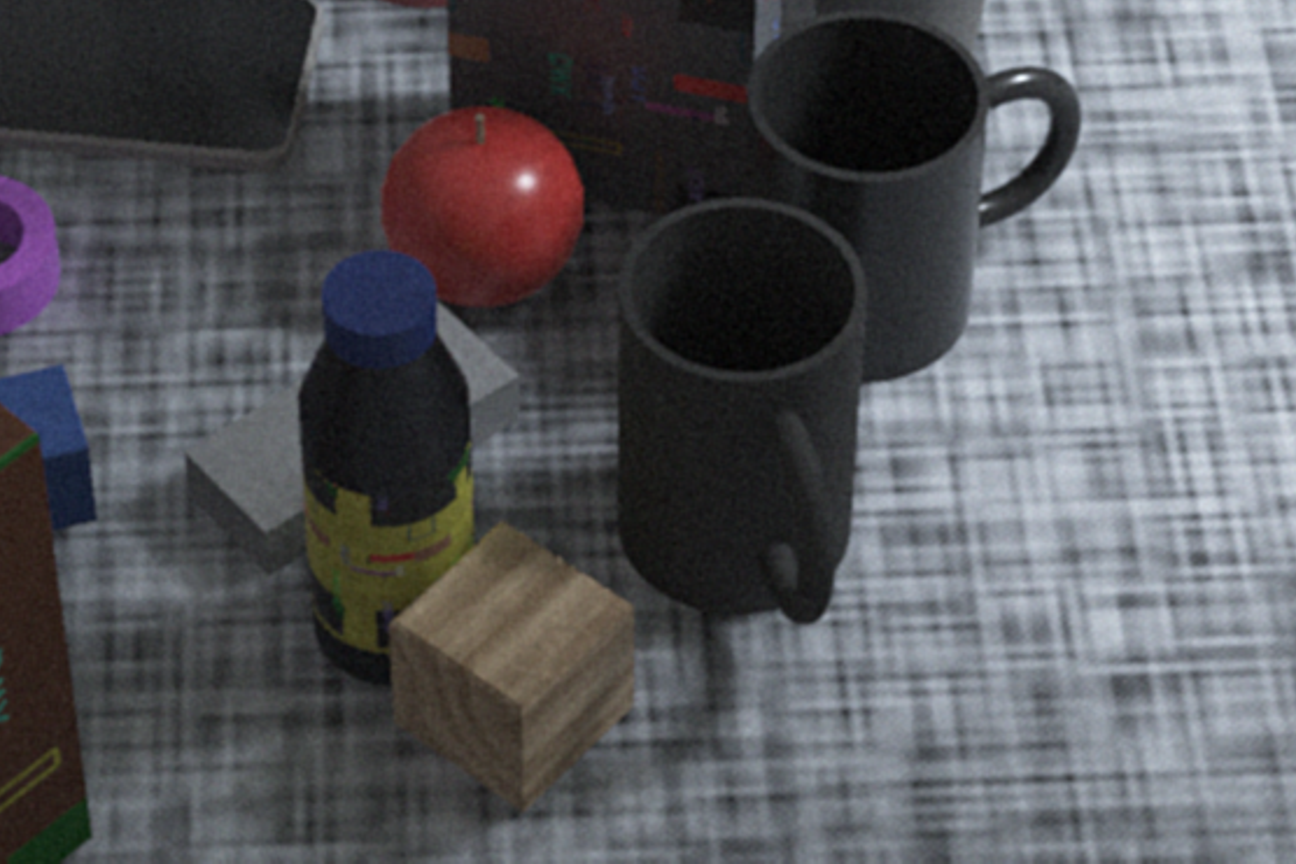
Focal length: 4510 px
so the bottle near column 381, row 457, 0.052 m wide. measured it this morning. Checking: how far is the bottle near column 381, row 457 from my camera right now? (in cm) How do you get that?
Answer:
Physical size = 5.2 cm (given)
Edge pixels: (301, 469), (471, 463)
Size in the image = sqrt((471 - 301)^2 + (469 - 463)^2) = 170 px
Distance = focal length * physical size / size in the image = 4510 * 5.2 / 170 = 138.0 cm
